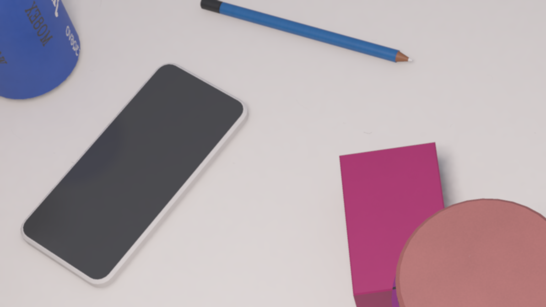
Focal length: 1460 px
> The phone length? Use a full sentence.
The true length of the phone, not its pixel size, is 142 millimetres.
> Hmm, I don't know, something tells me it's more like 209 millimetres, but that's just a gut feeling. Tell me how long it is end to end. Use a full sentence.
The span of the phone along its longest direction is 142 millimetres.
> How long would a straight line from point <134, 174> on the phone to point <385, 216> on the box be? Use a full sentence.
The Euclidean distance from point <134, 174> on the phone to point <385, 216> on the box measures 160 millimetres.
